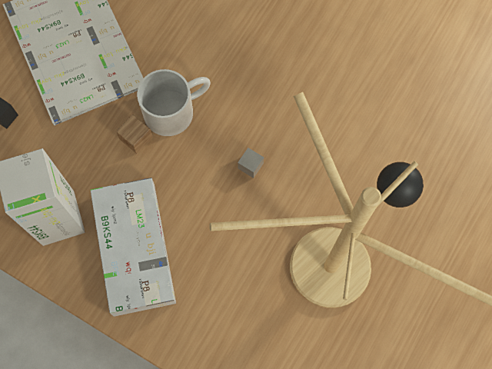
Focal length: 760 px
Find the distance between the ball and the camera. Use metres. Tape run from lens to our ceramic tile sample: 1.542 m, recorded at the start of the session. 0.916 m
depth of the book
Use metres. 1.239 m
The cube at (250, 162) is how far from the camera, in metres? 1.165 m
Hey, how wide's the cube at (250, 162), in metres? 0.032 m
